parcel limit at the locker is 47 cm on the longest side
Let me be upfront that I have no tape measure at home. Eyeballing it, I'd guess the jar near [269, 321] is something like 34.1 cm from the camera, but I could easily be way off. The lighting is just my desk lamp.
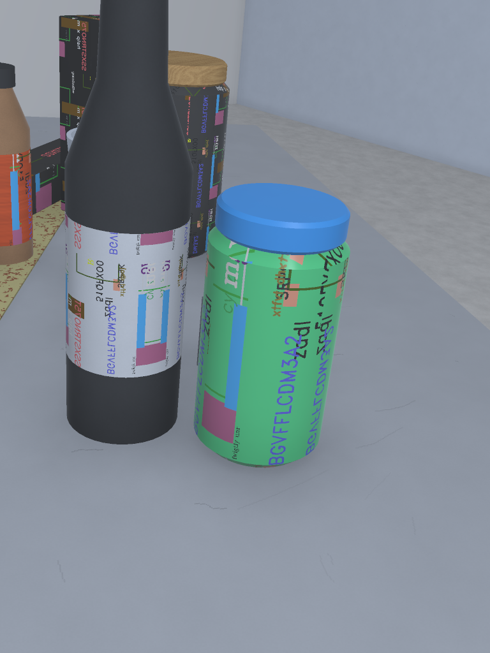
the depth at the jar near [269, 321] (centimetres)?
35.5 cm.
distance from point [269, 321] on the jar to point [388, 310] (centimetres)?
25.1 cm.
